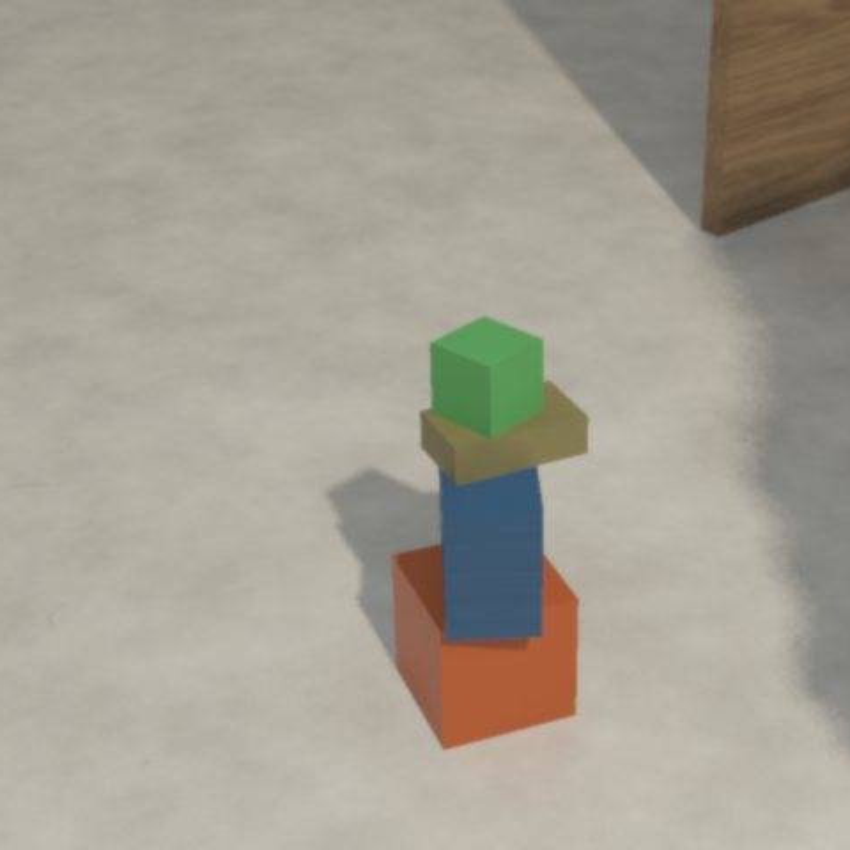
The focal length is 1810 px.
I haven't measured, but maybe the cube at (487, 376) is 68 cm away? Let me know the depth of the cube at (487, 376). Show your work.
True size ≈ 3.6 cm
Endpoints: (431, 377), (542, 377)
Apparent size = 542 − 431 = 111 px
Distance = focal length × true size / apparent size = 1810 × 3.6 / 111 = 58.7 cm
